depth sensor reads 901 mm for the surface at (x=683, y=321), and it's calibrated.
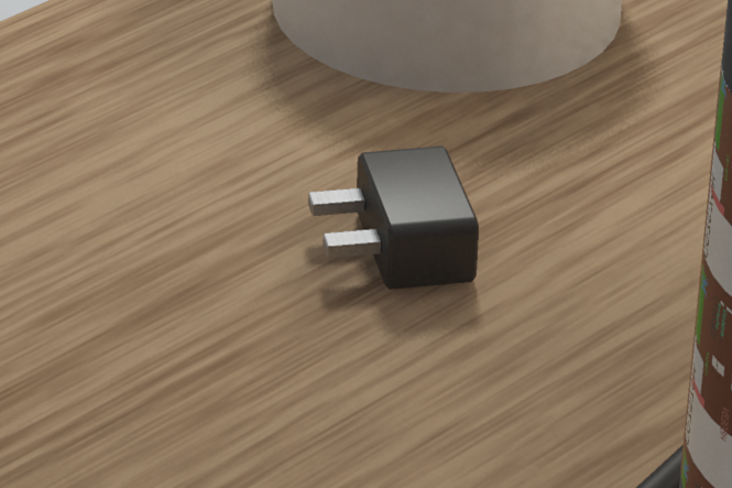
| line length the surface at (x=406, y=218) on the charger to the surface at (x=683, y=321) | 81 mm |
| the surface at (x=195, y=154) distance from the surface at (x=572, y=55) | 127 mm |
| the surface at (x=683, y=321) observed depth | 901 mm |
